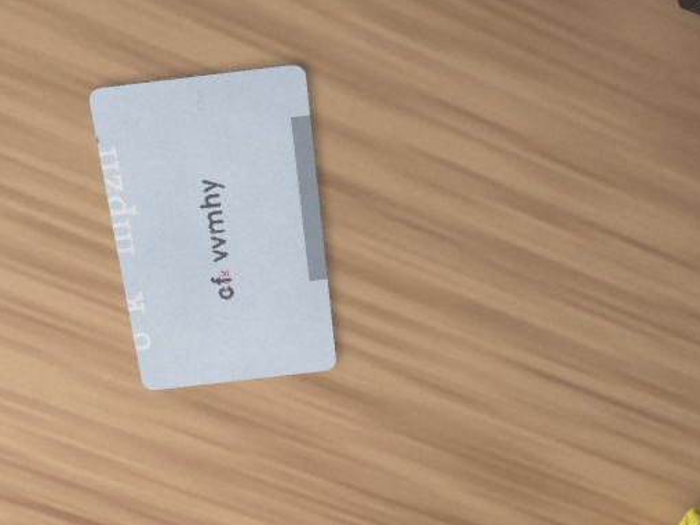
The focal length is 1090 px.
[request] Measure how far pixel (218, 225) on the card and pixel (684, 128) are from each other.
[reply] 12.2cm.
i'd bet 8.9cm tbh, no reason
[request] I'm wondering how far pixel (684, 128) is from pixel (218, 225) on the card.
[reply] 12.2cm.
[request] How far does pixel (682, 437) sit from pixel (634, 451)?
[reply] 1.4cm.
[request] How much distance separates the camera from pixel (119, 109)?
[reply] 26.7cm.
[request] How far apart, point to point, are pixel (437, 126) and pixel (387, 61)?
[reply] 2.1cm.
